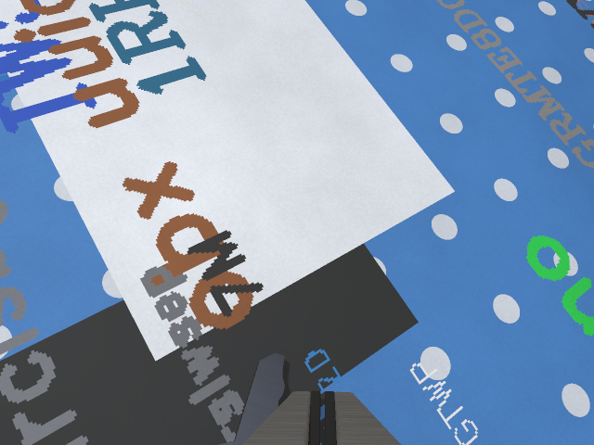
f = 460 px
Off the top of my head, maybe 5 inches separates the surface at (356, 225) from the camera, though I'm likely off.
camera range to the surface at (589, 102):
7 inches
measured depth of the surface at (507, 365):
5 inches
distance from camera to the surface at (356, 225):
6 inches
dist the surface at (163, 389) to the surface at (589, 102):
8 inches
